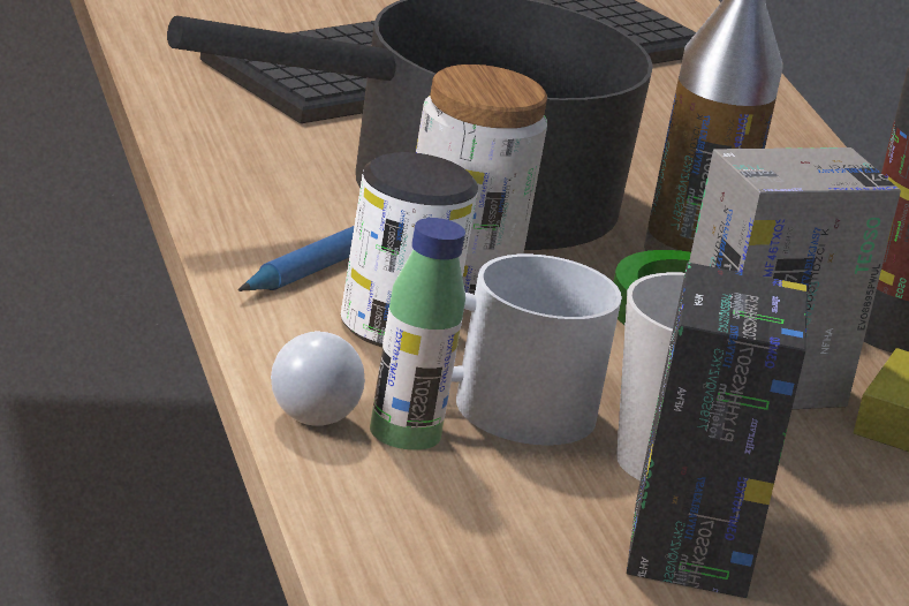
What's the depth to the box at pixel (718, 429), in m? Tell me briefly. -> Estimated at 1.63 meters.
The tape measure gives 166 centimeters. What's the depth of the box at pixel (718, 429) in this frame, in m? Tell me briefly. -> Depth: 1.66 meters.
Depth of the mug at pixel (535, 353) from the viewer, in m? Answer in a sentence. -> The camera is 1.81 meters from the mug at pixel (535, 353).
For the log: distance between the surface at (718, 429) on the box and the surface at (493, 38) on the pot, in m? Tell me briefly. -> Straight line: 0.64 meters.
